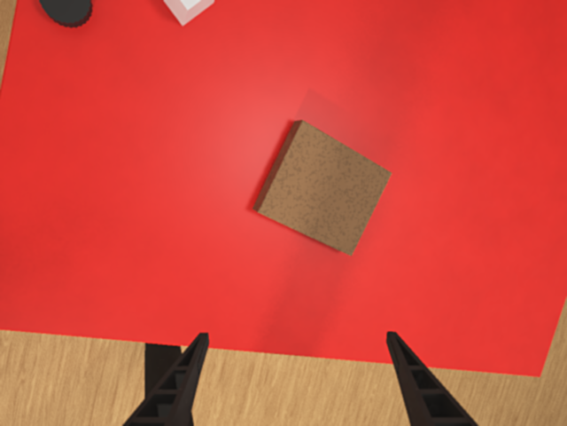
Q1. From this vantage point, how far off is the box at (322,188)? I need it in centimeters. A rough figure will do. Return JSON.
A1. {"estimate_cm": 44}

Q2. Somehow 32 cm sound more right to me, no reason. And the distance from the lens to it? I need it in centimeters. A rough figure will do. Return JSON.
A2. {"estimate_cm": 44}

